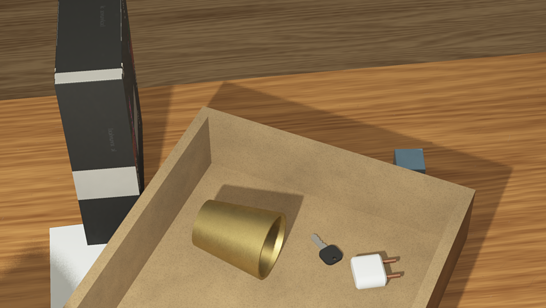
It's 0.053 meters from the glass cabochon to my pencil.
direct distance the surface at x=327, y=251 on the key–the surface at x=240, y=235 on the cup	0.106 meters
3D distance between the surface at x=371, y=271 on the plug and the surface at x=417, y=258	0.06 meters
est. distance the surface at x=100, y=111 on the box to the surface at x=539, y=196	0.484 meters
